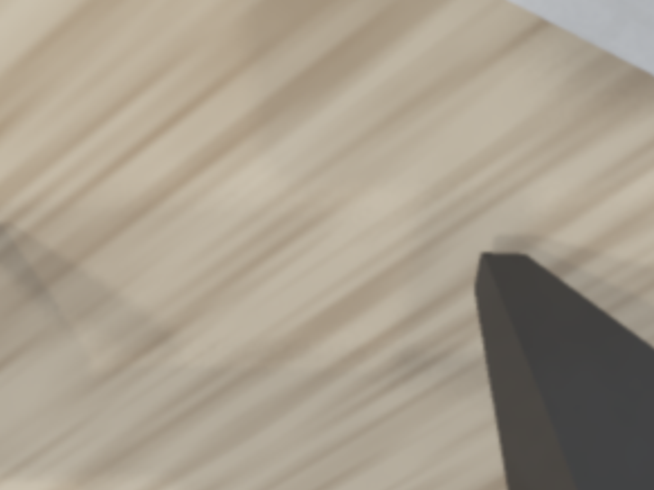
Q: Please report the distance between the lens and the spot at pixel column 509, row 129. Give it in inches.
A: 5.9
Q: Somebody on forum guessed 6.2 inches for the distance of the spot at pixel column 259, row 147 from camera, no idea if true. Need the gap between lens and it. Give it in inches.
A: 5.8
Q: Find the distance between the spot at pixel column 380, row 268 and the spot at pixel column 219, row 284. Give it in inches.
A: 0.9
